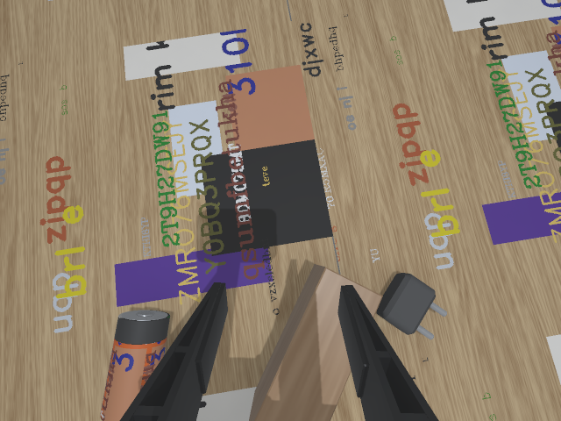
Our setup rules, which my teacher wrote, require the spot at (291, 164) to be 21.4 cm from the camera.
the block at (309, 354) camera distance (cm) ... 14.7
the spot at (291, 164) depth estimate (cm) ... 22.5
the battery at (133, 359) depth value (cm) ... 17
